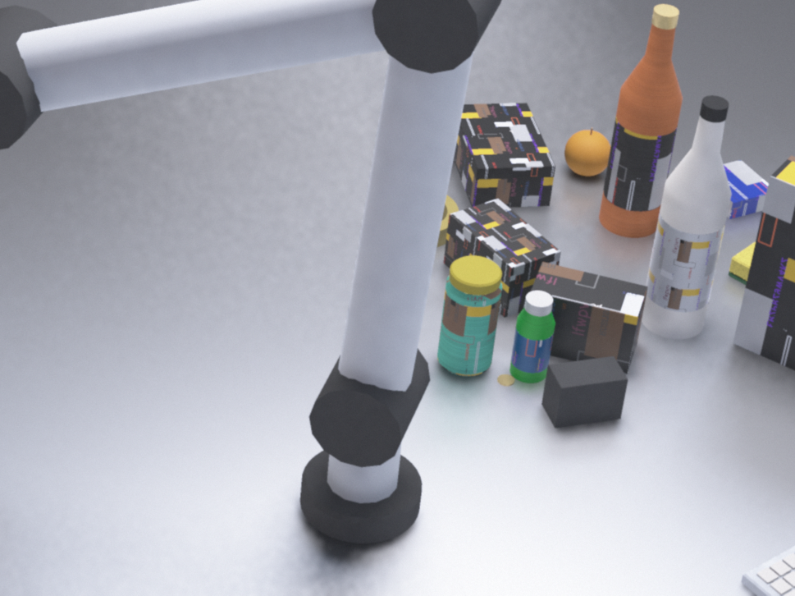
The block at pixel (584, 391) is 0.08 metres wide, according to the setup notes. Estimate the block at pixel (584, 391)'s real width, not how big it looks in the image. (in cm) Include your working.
True size = 8.0 cm (your figure)
No estimate is needed, so the answer is 8.0 cm.
